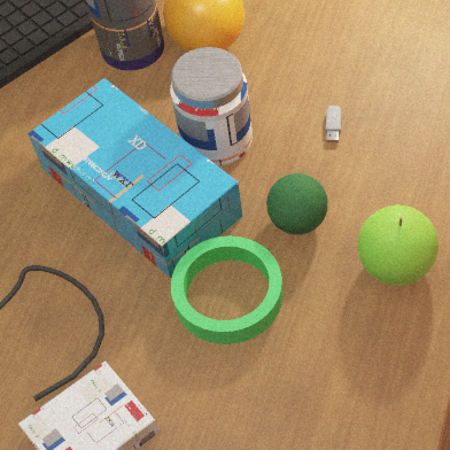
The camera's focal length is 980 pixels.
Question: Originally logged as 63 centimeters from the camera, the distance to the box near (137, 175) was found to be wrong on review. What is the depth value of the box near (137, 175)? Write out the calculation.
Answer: Real size ≈ 19.0 cm
Edges: (62, 109), (212, 237)
Size in pixels = √((212 − 62)² + (237 − 109)²) = 197 px
Distance from the camera = focal length × real size / size in pixels = 980 × 19.0 / 197 = 94.5 cm
